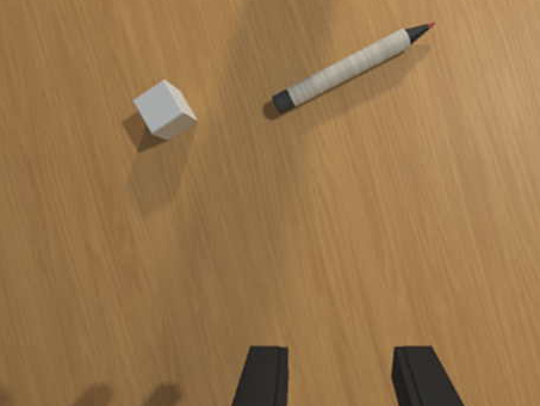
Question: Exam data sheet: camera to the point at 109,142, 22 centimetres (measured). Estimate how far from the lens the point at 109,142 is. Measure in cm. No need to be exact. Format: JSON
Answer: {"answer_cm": 22}

